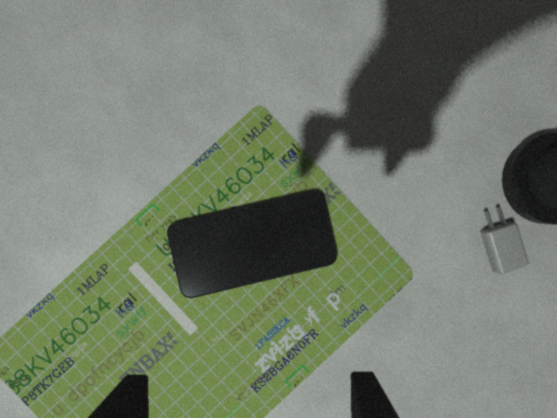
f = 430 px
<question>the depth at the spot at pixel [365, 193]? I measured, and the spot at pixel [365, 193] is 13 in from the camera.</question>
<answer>13 in.</answer>
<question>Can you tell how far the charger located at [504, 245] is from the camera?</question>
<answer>12.6 in.</answer>
